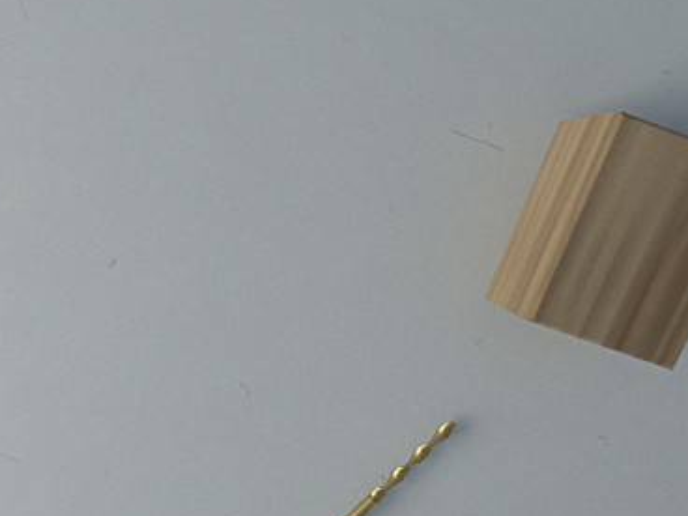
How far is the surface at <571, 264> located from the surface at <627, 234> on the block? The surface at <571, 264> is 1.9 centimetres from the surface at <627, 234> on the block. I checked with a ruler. 1.9 centimetres
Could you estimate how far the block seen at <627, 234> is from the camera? 23.9 centimetres
